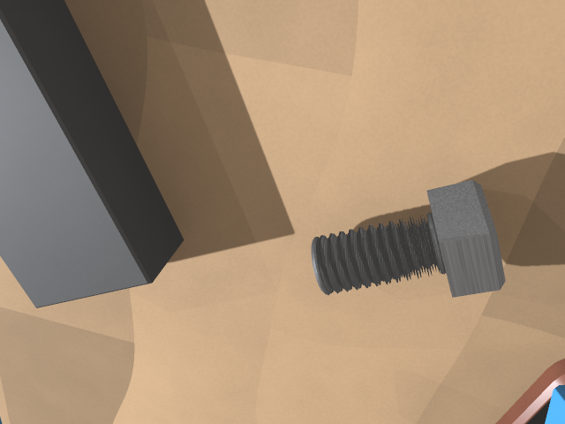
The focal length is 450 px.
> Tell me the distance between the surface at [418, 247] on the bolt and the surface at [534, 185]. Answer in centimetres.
4
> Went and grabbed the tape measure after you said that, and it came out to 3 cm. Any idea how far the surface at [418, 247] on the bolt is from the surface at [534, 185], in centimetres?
3
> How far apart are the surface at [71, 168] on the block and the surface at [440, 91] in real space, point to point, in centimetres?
8
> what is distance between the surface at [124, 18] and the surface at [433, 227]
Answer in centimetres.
8
